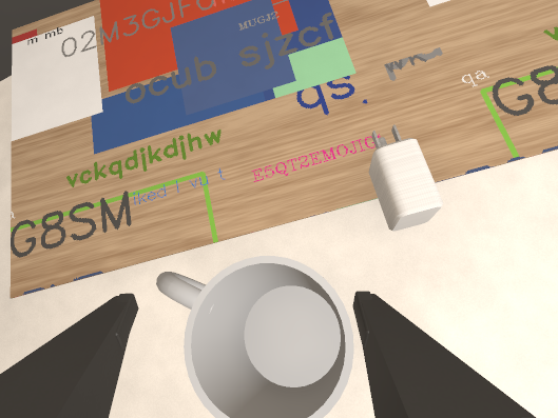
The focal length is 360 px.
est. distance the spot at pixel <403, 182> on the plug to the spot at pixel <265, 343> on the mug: 126 millimetres
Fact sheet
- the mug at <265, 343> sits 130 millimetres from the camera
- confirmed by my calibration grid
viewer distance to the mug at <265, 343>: 130 millimetres
